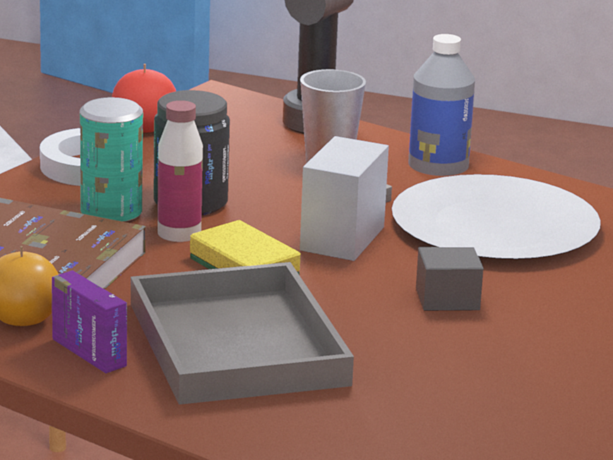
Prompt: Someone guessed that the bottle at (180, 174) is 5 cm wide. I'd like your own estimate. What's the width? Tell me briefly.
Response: The width of the bottle at (180, 174) is 4 cm.

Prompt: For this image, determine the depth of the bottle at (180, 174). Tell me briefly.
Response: The depth of the bottle at (180, 174) is 208 cm.

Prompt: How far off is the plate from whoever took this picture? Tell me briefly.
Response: Measured from the camera, the plate is 218 cm away.

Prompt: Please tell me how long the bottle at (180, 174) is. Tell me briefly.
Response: The span of the bottle at (180, 174) along its longest direction is 15 cm.

